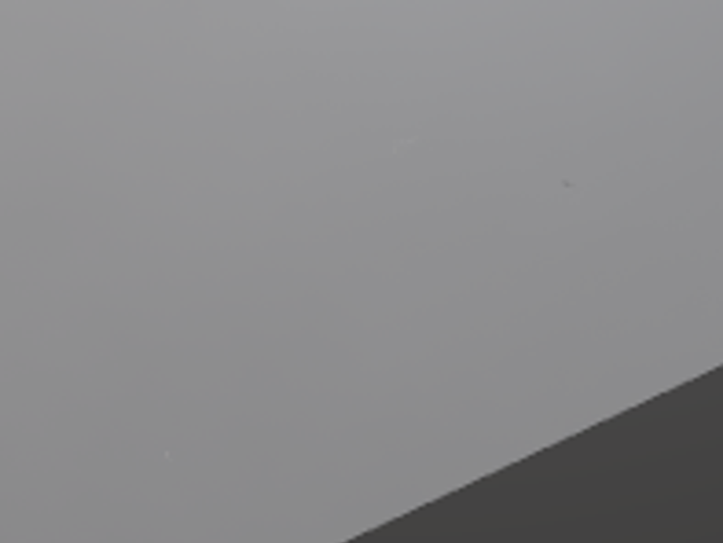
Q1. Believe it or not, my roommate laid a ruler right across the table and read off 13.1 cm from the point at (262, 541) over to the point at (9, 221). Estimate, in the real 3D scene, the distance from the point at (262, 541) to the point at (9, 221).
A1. 13.1 cm.

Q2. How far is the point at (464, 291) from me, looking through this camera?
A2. 50.8 cm.

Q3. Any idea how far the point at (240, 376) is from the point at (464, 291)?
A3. 7.6 cm.

